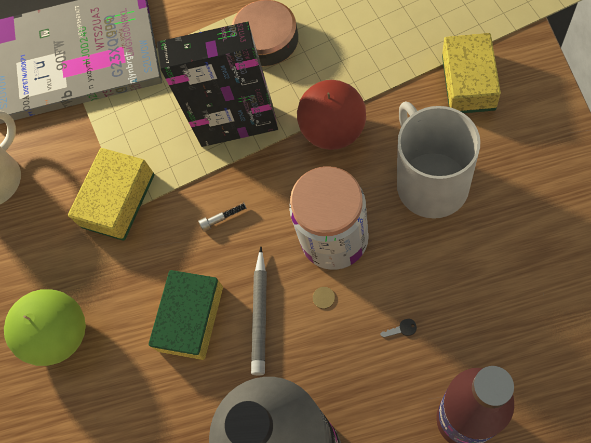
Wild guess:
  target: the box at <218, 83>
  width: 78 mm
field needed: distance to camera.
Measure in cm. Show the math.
True span ≈ 10.1 cm
Edge pixels: (174, 95), (264, 75)
Span in pixels = sqrt((264 - 174)^2 + (95 - 75)^2) = 92 px
Focal length ≈ 720 px
Distance from the camera = focal length * true span / span in pixels = 720 * 10.1 / 92 = 79.0 cm
